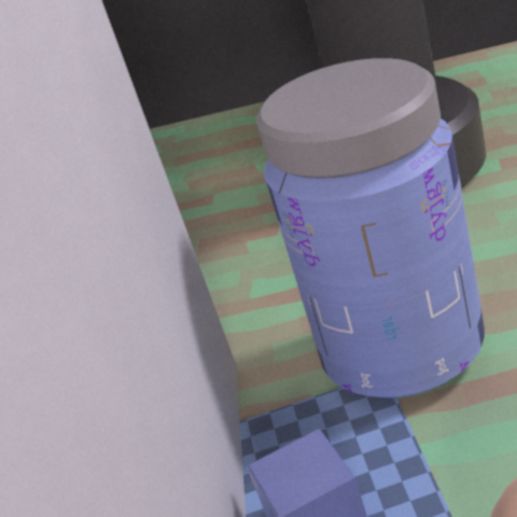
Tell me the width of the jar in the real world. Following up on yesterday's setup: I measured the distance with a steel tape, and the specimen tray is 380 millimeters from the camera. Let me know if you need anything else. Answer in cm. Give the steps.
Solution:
Distance from the camera ≈ 28.1 cm
Edges: (289, 255), (462, 203)
Apparent size = √((462 − 289)² + (255 − 203)²) = 181 px
Focal length ≈ 890 px
Physical size = distance from the camera × apparent size ÷ focal length = 28.1 × 181 ÷ 890 = 5.7 cm
